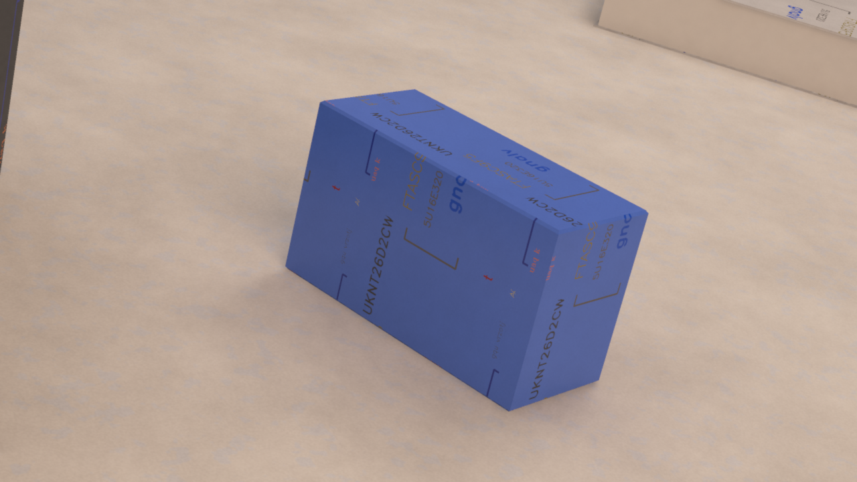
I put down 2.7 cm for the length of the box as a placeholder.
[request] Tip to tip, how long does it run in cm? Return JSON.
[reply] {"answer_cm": 10.1}
